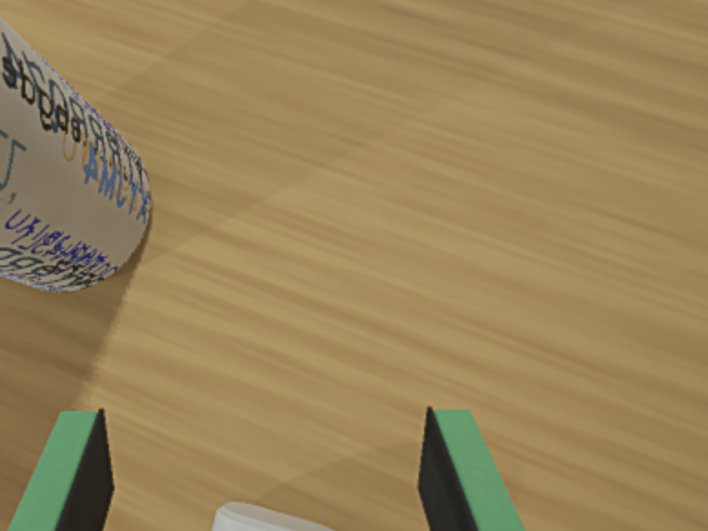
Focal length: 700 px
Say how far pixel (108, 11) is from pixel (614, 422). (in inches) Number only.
7.5

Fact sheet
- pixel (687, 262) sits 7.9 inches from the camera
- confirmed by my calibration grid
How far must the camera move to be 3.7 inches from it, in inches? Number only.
4.2

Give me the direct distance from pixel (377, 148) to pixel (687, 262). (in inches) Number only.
3.5

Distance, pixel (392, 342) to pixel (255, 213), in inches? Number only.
2.2

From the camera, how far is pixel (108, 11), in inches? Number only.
9

